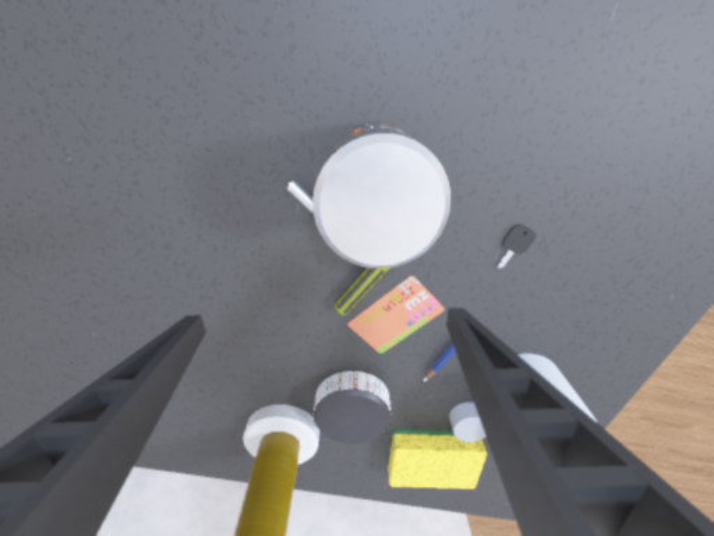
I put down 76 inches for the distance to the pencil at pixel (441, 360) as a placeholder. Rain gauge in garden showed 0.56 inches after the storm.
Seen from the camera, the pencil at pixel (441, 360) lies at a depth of 14 inches.
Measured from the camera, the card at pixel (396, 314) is 13.3 inches away.
